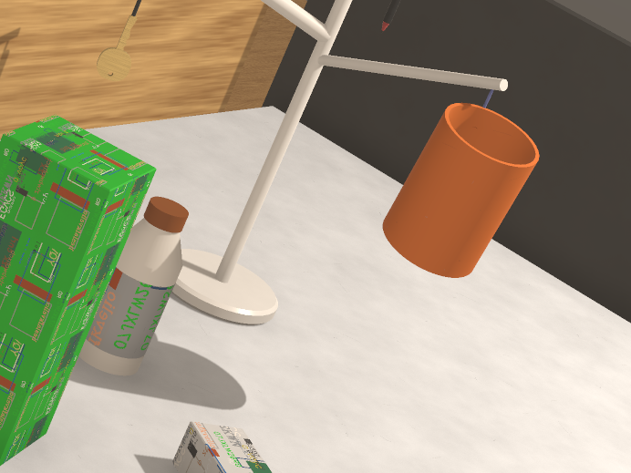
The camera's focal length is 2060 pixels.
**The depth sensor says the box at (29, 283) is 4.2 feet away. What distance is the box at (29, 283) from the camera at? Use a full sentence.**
The camera is separated from the box at (29, 283) by 4.2 feet.

